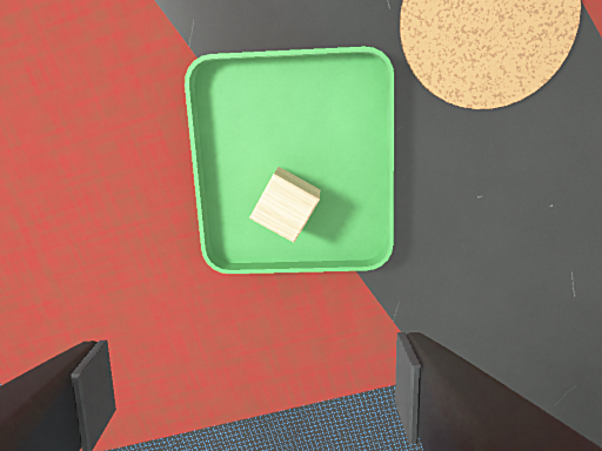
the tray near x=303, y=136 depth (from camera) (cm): 32.1
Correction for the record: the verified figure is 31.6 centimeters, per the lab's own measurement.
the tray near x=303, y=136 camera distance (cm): 31.6
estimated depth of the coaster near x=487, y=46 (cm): 29.6
